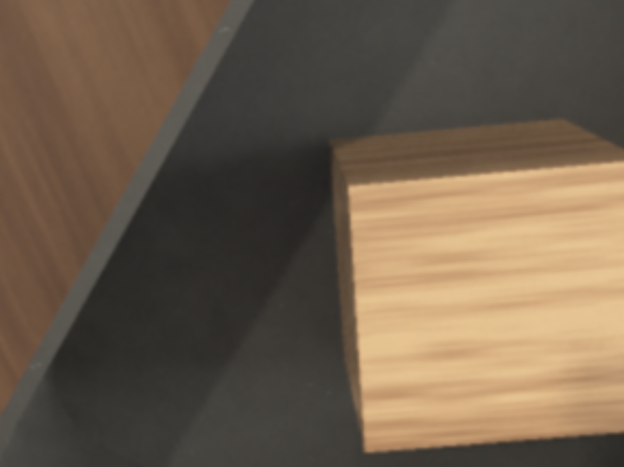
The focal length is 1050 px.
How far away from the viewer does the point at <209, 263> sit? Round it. 26 centimeters
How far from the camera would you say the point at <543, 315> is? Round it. 20 centimeters
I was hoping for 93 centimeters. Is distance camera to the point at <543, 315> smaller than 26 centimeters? yes
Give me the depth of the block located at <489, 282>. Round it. 20 centimeters
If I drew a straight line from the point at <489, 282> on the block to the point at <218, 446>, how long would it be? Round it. 10 centimeters
